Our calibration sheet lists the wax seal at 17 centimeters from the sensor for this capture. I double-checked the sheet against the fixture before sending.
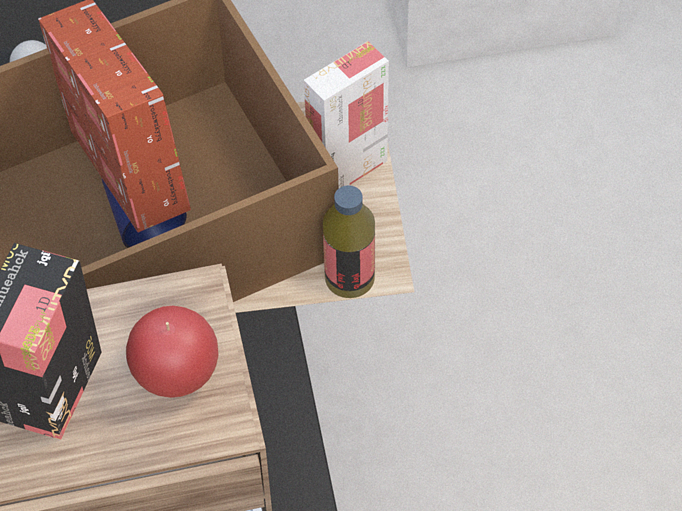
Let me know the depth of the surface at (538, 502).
284 centimeters
